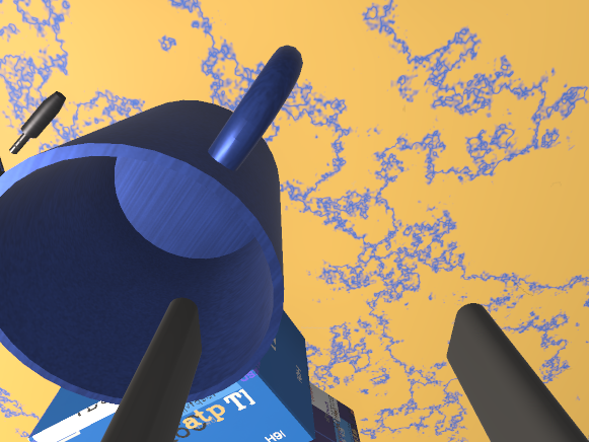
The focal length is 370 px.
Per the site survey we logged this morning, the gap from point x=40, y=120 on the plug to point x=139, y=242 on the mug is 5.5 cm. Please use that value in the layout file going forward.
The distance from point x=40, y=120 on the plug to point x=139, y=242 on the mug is 5.5 cm.
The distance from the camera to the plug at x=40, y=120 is 13 cm.
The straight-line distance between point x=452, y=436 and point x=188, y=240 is 18.8 cm.
